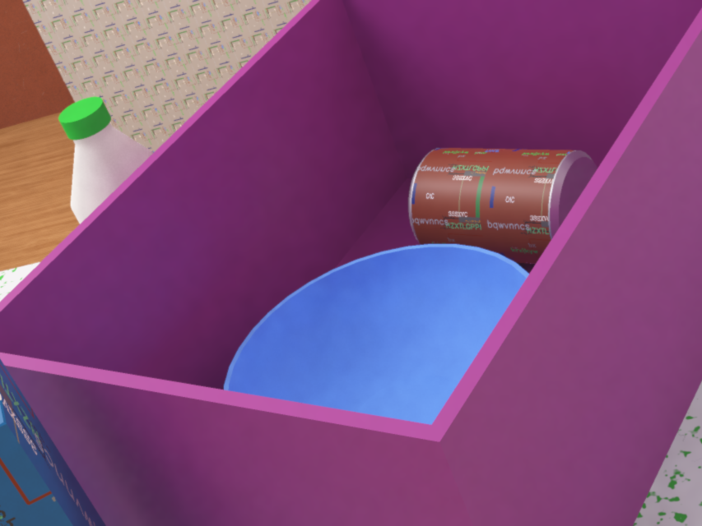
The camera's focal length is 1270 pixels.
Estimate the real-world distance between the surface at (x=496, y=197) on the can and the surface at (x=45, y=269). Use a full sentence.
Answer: The surface at (x=496, y=197) on the can and the surface at (x=45, y=269) are 11.1 inches apart.
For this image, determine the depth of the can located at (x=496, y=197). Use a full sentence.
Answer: The range from the camera to the can located at (x=496, y=197) is 31.5 inches.
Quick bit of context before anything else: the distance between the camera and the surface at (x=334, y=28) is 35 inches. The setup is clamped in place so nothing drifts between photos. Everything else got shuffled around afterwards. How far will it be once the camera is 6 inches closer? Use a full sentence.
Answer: Going by the figure you gave, it's 29 inches.
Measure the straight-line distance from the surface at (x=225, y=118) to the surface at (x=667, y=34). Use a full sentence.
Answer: In the real scene, the surface at (x=225, y=118) and the surface at (x=667, y=34) are separated by 11 inches, point to point.
